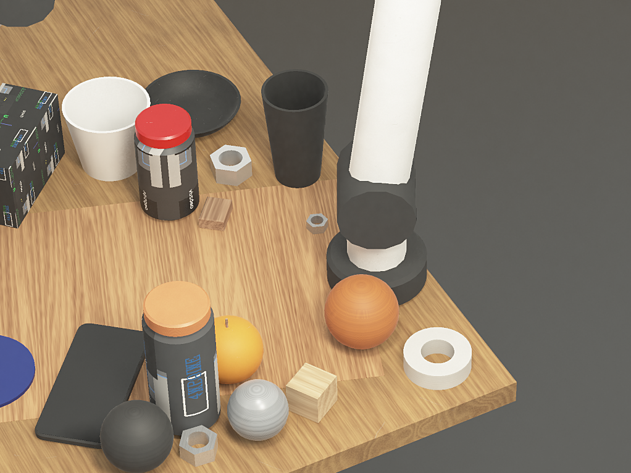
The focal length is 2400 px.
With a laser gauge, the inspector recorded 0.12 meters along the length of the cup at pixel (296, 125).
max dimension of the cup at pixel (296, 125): 0.12 meters.
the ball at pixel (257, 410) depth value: 2.12 meters.
